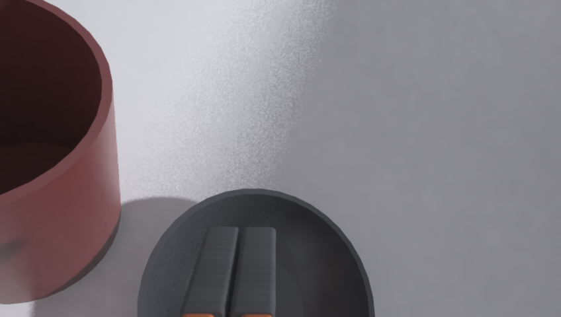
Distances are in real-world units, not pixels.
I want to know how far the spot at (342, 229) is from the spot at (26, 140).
about 7 in
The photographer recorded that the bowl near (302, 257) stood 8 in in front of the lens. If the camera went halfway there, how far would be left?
4 in
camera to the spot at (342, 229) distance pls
about 9 in
